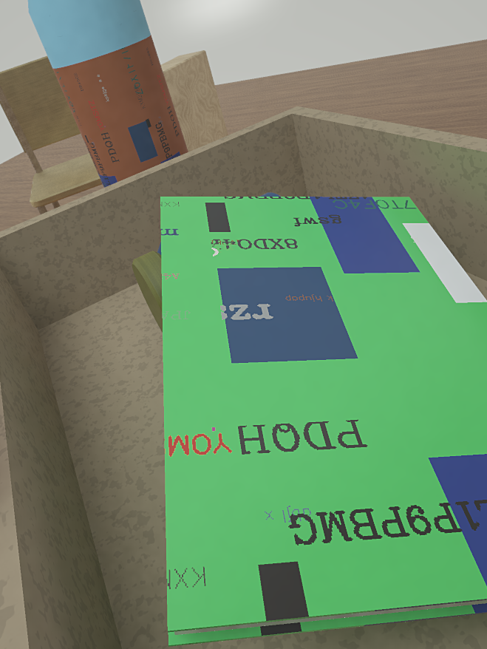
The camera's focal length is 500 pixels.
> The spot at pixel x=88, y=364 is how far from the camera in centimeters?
31
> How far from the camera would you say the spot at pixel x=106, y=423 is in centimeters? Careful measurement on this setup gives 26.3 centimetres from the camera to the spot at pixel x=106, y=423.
26.3
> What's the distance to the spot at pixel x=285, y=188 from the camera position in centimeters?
40.1
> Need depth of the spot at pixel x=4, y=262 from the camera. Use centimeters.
32.9
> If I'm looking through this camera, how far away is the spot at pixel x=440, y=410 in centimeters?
16.6
